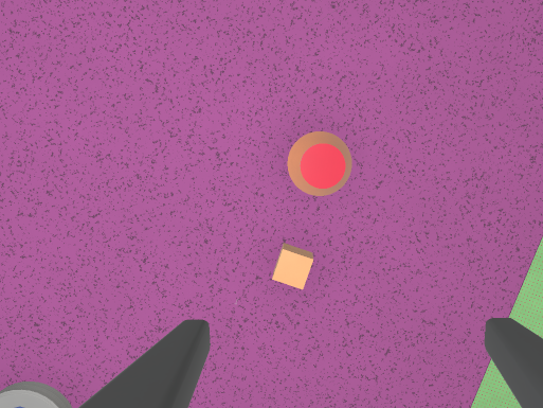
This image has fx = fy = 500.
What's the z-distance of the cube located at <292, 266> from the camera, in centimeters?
about 45.4 cm
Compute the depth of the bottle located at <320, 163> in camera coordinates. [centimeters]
about 32.8 cm
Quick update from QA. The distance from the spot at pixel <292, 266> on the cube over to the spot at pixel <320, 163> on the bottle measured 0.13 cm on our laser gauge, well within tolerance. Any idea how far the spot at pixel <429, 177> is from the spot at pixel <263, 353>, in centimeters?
about 23.6 cm
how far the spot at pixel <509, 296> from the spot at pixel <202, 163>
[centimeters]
about 32.5 cm
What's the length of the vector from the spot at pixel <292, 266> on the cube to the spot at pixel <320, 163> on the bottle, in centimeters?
0.13 cm can't be right. It looks like about 15.2 cm.
